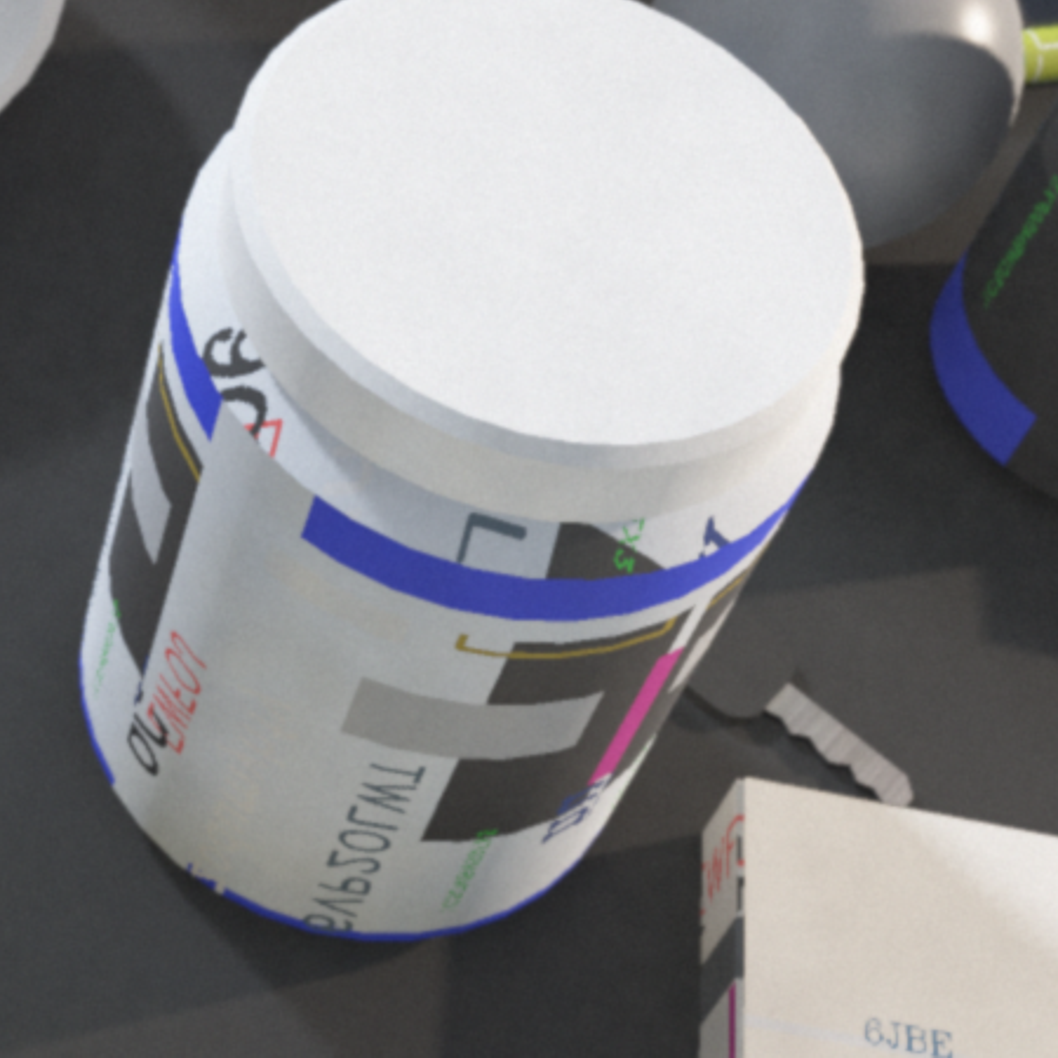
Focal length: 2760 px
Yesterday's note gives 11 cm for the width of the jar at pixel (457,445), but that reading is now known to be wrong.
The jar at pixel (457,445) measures 8 cm across.
